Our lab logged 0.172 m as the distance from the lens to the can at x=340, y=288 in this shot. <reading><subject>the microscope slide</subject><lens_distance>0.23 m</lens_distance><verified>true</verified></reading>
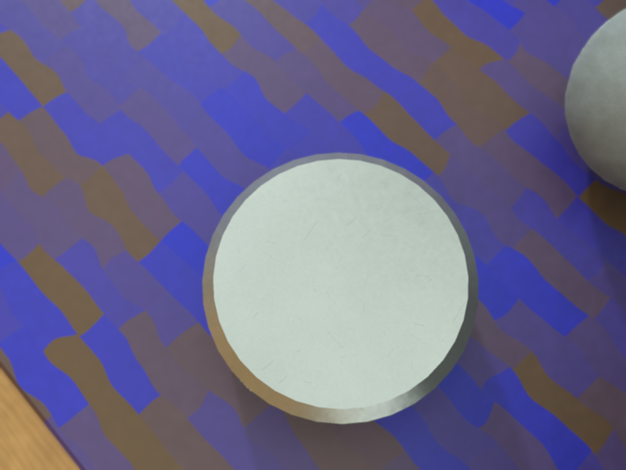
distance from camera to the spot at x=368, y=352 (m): 0.167
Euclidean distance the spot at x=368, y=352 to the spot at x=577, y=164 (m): 0.104
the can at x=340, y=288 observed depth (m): 0.172
